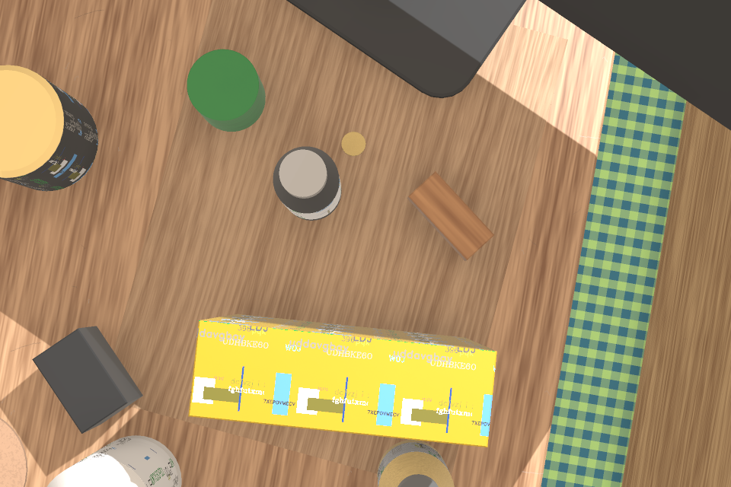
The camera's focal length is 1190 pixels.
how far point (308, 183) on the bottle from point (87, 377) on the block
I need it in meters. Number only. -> 0.212
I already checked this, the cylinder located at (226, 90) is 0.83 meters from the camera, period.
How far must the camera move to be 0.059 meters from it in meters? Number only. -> 0.771
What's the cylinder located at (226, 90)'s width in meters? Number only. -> 0.049
